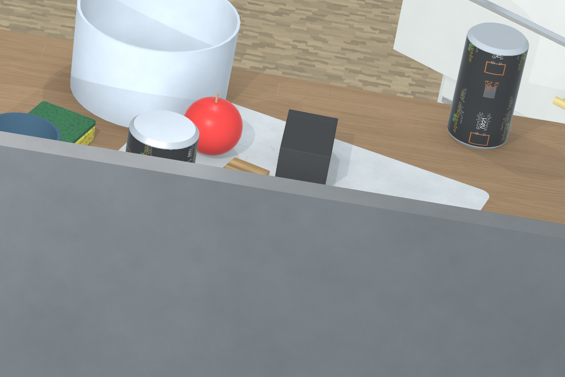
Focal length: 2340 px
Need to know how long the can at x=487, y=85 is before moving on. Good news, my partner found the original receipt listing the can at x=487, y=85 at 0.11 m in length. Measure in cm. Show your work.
True size: about 11.0 cm (from the question)
No estimate is needed, so the answer is 11.0 cm.
